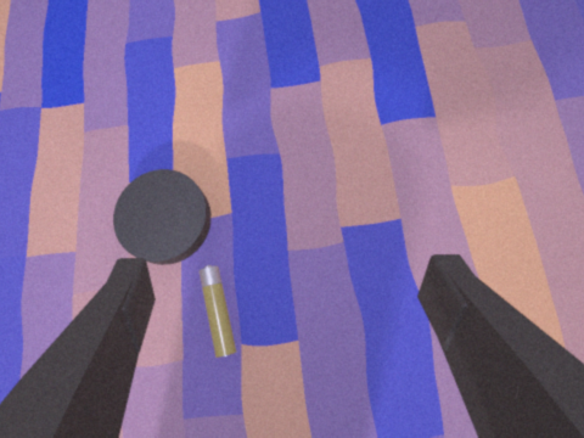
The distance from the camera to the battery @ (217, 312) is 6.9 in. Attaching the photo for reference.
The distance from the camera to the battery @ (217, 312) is 6.9 in.
